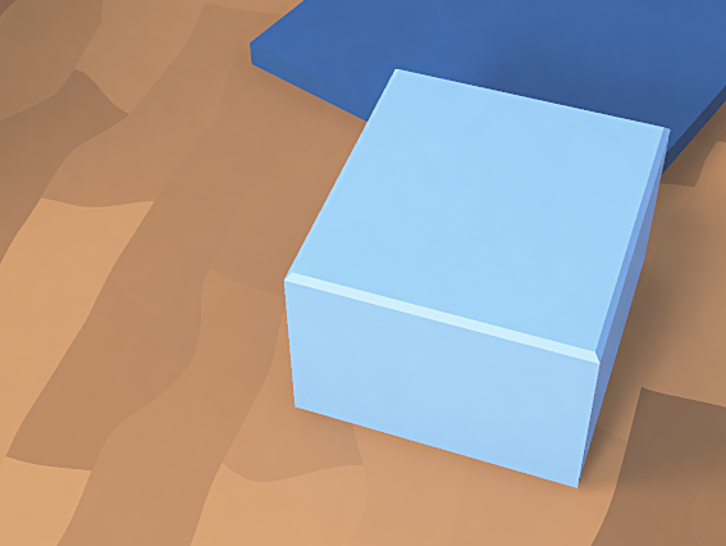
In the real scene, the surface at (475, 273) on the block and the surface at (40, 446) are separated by 8 centimetres, point to point.
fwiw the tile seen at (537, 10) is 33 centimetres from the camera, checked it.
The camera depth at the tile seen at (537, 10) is 33 centimetres.
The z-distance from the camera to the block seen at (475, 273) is 23 centimetres.
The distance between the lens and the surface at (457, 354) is 23 centimetres.
